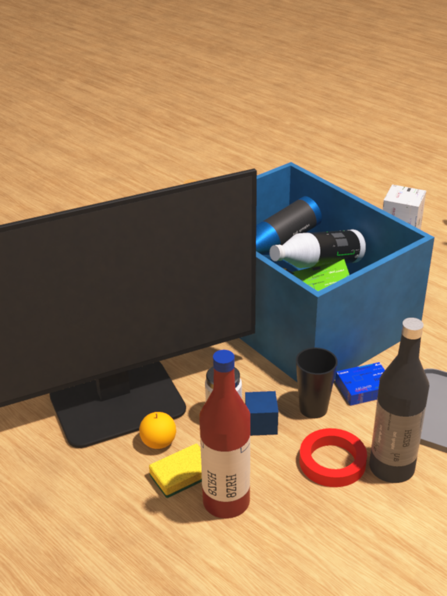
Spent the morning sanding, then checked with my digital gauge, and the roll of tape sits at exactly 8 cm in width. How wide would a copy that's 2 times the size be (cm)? 16 cm
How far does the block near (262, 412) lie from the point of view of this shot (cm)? 106 cm
